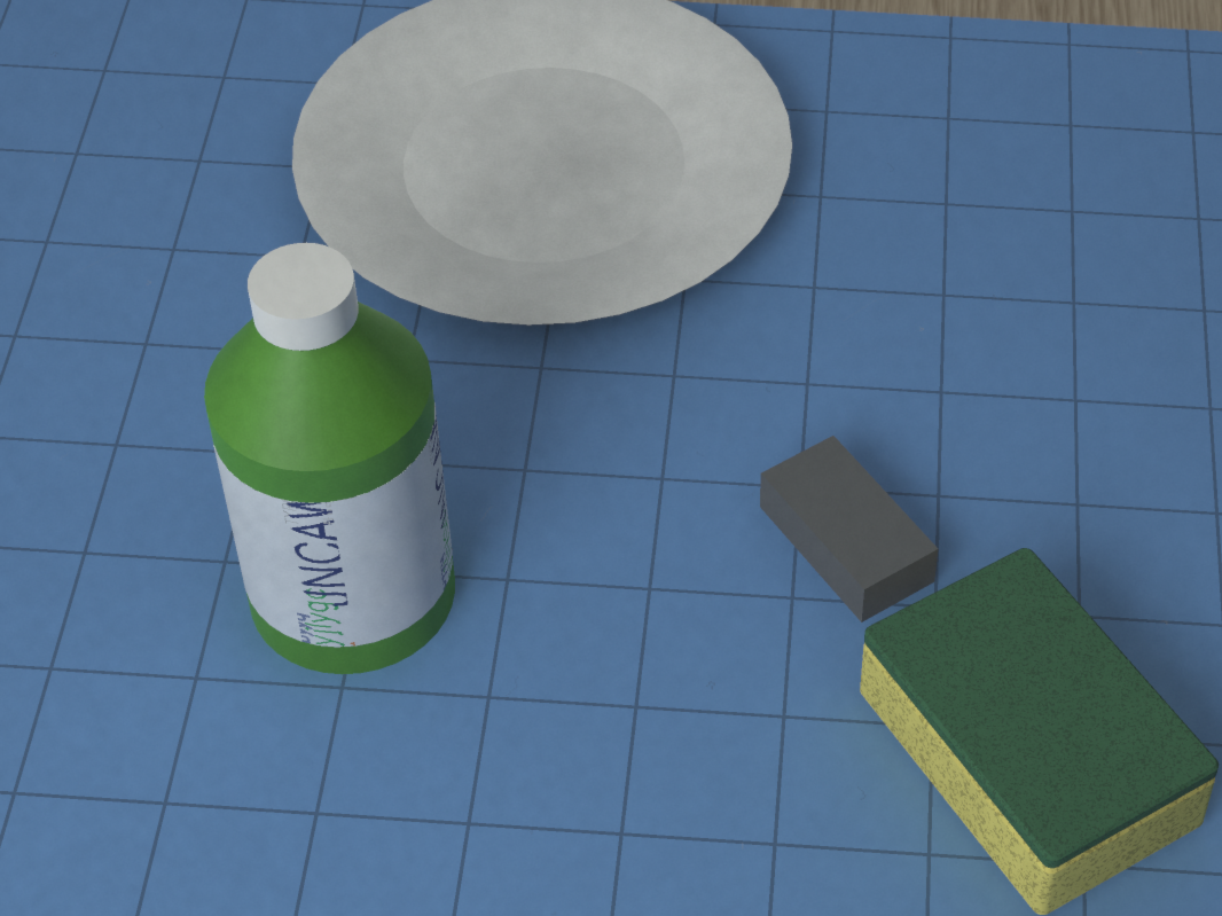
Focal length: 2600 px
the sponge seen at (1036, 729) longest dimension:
4 inches
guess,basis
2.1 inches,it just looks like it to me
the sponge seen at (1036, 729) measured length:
4 inches
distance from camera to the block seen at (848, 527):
33.3 inches
